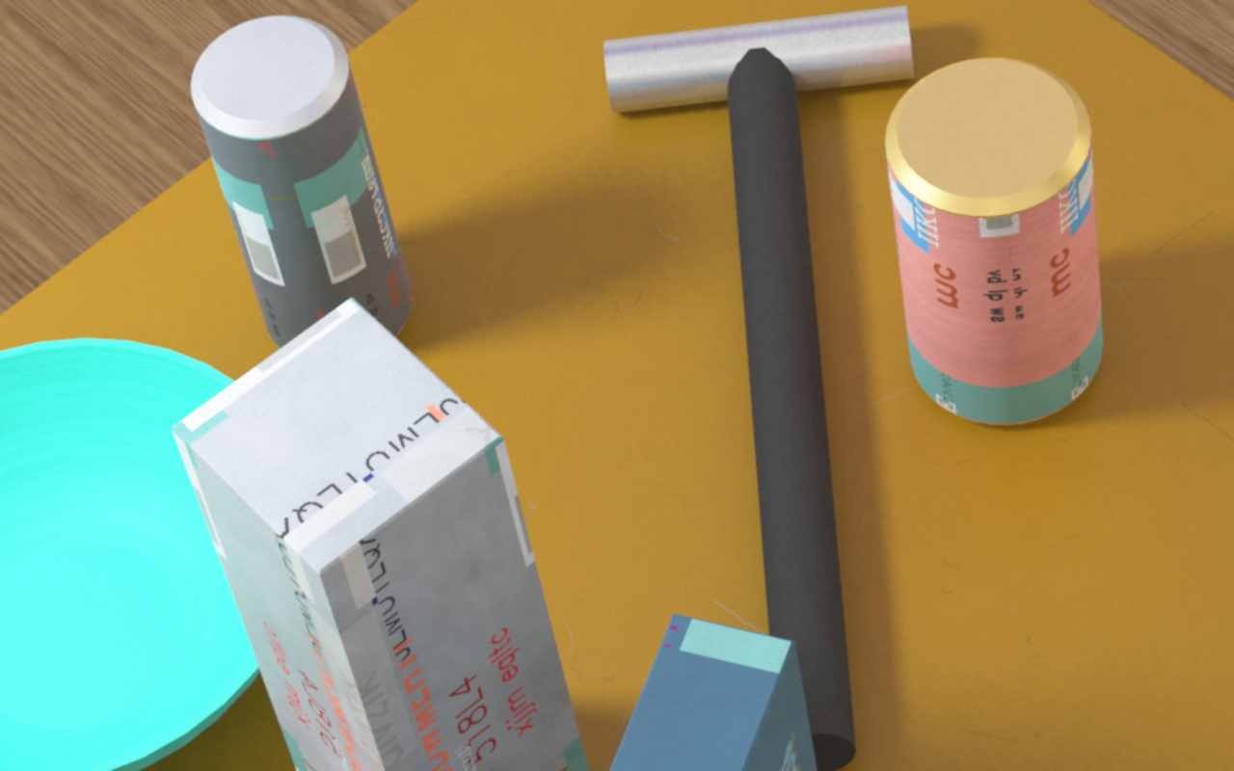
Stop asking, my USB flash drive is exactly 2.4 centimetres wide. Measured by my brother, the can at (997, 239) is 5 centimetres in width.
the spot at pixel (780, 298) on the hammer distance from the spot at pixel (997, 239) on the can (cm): 9
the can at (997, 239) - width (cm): 5
